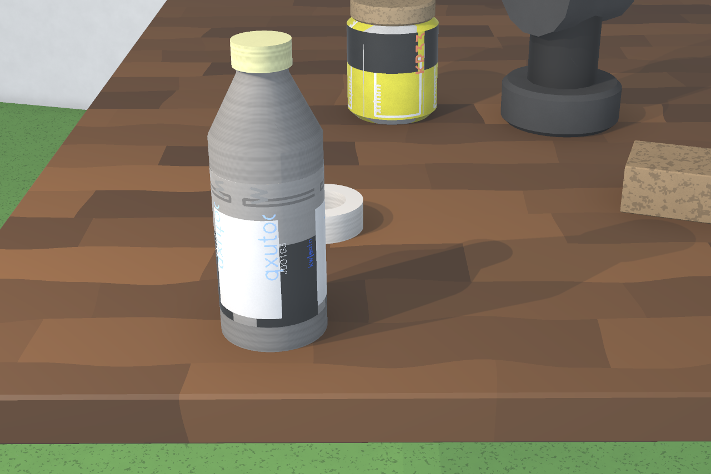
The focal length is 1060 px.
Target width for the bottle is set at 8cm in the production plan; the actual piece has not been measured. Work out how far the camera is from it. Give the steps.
Real size ≈ 5.7 cm
Edges: (211, 195), (324, 187)
Apparent size = sqrt((324 - 211)^2 + (195 - 187)^2) = 113 px
Distance = focal length * real size / apparent size = 1060 * 5.7 / 113 = 53.5 cm
